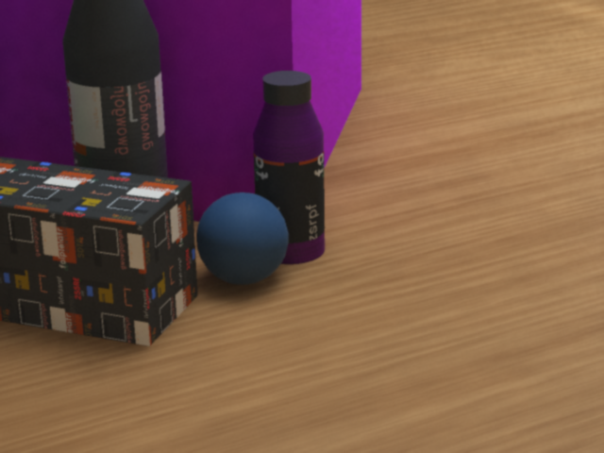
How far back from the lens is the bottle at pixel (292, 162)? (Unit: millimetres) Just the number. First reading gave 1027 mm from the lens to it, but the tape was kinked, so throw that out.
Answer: 830
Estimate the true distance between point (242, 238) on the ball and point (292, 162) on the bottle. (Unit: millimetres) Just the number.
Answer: 63
